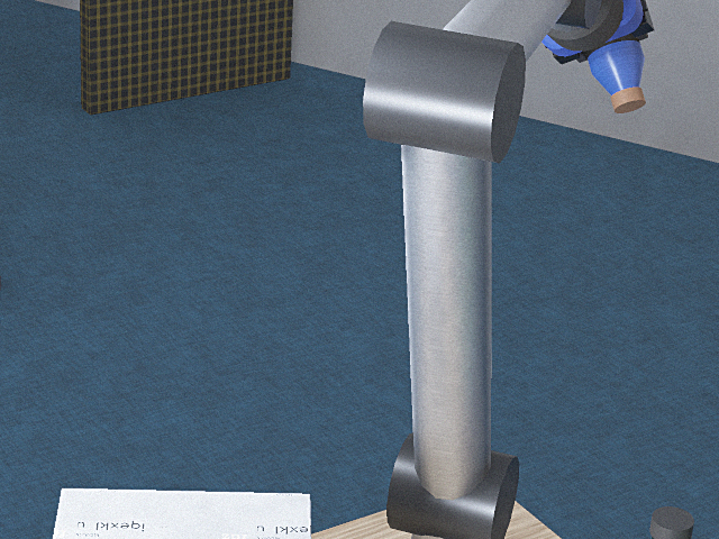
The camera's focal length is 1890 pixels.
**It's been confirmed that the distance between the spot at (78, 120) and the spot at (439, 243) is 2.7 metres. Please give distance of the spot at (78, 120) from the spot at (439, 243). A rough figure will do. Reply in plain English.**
Straight line: 2.7 metres.

